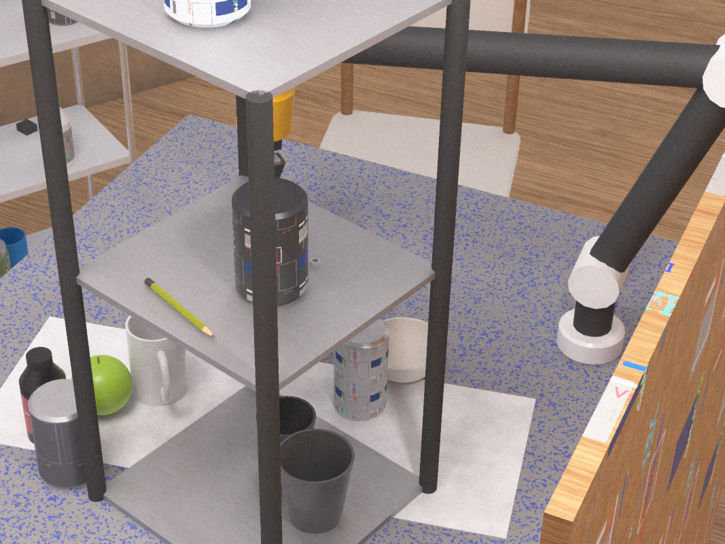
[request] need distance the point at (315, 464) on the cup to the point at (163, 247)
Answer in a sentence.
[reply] Going straight from the point at (315, 464) on the cup to the point at (163, 247) covers 12.4 inches.
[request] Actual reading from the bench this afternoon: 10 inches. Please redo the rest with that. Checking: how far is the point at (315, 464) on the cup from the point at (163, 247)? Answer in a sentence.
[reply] Between the point at (315, 464) on the cup and the point at (163, 247), the distance is 10 inches.
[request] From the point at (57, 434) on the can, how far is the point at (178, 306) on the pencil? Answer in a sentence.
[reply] The point at (57, 434) on the can and the point at (178, 306) on the pencil are 9.3 inches apart.
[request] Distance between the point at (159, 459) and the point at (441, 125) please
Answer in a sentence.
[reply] In the real scene, the point at (159, 459) and the point at (441, 125) are separated by 18.3 inches, point to point.
